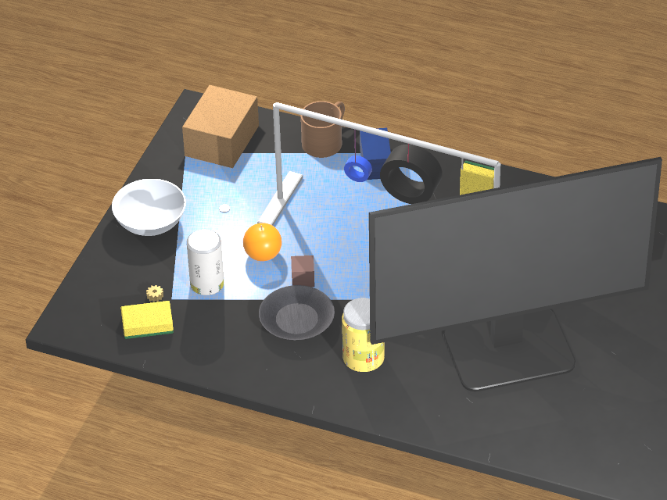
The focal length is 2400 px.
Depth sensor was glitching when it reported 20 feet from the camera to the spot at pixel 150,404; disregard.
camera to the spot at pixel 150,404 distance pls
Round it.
17 feet

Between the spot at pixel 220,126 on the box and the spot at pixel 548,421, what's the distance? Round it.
3 feet

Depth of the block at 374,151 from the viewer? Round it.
16 feet

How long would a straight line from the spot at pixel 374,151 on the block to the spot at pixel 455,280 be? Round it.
2 feet

